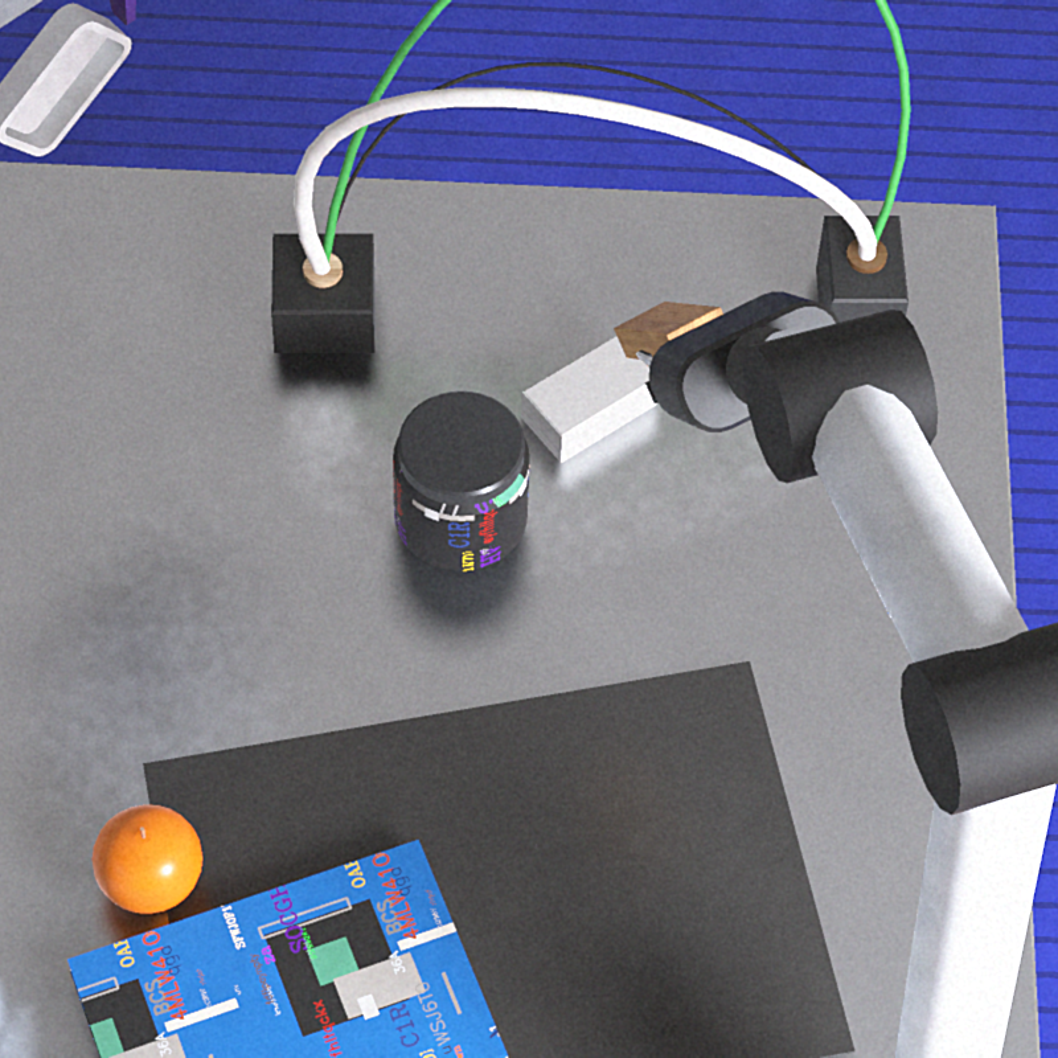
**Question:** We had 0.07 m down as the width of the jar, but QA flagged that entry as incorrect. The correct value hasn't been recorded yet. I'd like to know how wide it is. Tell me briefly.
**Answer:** The jar measures 0.09 m across.

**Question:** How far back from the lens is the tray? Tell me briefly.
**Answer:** Measured from the camera, the tray is 2.06 m away.

